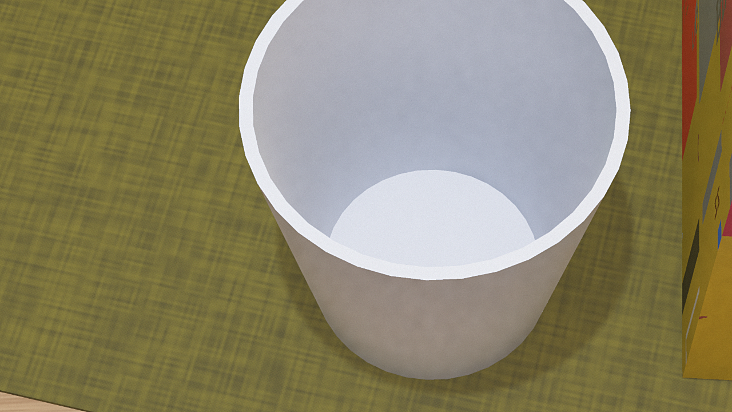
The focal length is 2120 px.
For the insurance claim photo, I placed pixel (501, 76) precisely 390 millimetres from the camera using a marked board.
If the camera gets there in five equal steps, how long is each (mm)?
78 millimetres

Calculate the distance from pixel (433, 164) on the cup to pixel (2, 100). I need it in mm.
89 millimetres

